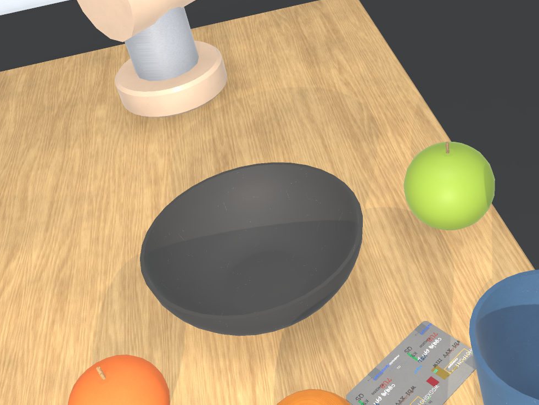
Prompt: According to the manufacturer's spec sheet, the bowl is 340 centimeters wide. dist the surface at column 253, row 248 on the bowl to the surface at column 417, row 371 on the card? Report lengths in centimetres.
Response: About 18.5 centimeters.

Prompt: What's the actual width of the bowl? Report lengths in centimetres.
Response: 340 centimeters can't be right. It looks like about 16.8 centimeters.

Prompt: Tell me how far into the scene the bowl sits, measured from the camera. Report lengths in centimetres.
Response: It's roughly 57.6 centimeters from the lens.

